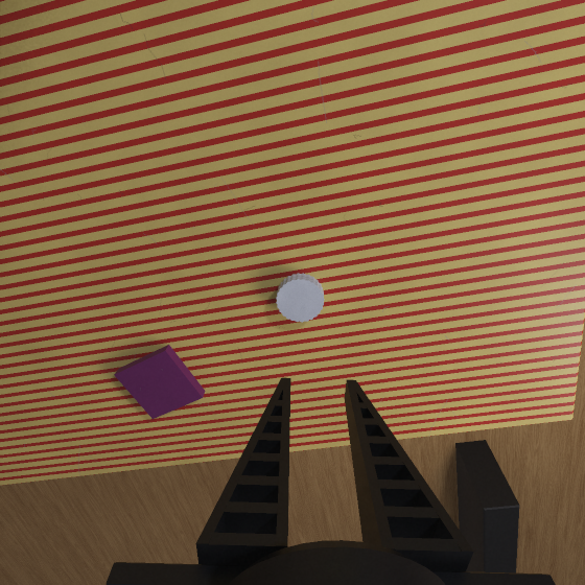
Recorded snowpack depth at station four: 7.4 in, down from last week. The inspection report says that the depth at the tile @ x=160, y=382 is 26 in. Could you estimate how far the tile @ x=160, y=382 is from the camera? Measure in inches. 26 in.
